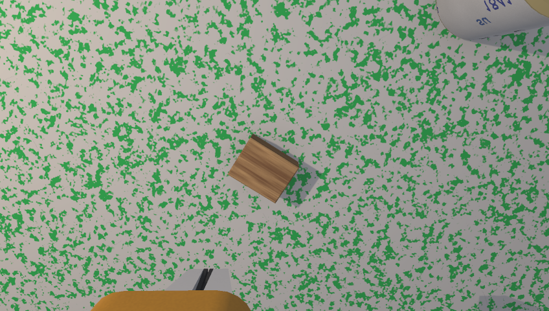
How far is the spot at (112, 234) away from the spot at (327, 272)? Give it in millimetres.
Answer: Around 233 millimeters.
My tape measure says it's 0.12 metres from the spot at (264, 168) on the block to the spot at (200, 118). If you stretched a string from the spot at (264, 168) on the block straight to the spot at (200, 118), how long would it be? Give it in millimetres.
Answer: 120 millimeters.
